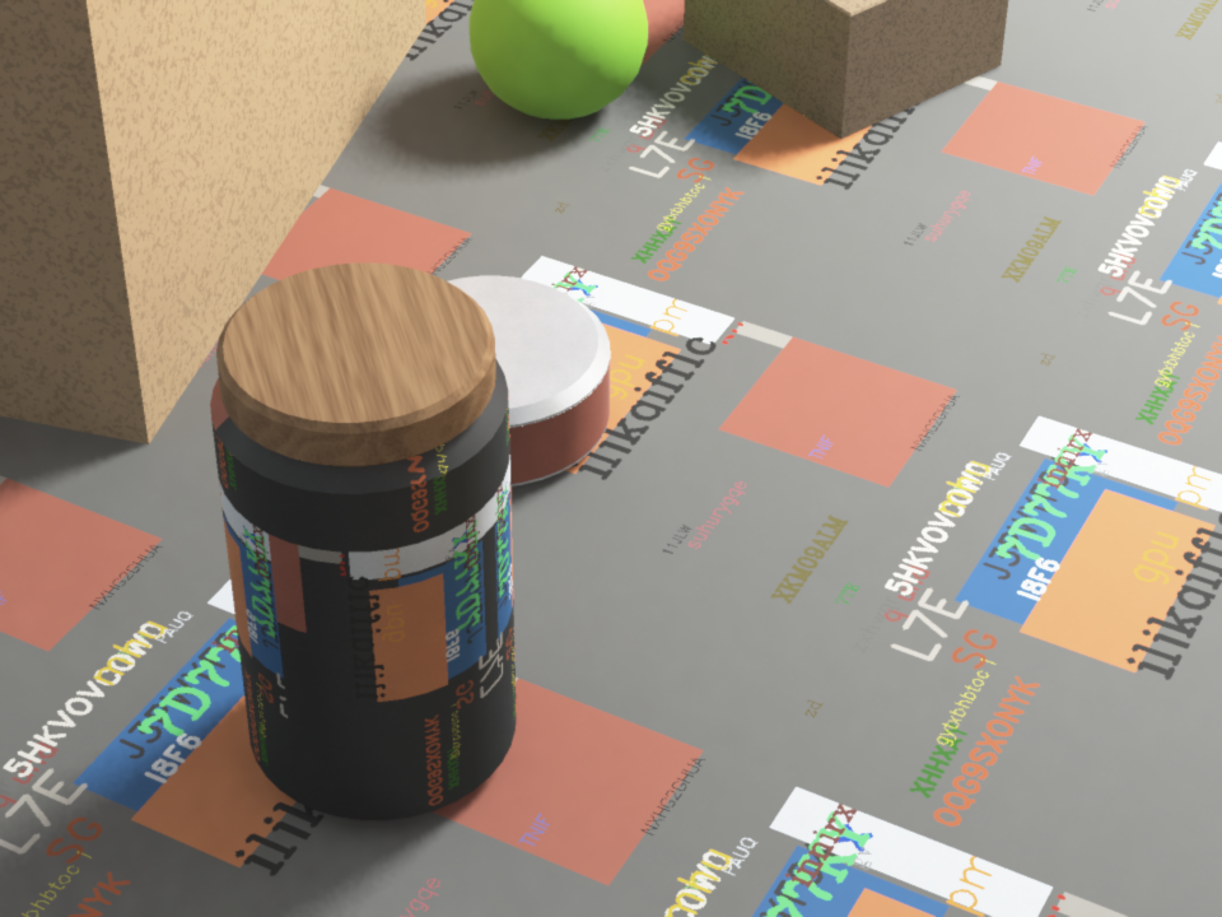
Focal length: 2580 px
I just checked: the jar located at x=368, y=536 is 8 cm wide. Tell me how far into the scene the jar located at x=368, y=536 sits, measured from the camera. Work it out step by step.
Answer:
Actual size = 8.0 cm (your figure)
Edge pixels: (228, 558), (511, 524)
Apparent size = √((511 - 228)² + (558 - 524)²) = 285 px
Distance = focal length × actual size / apparent size = 2580 × 8.0 / 285 = 72.4 cm
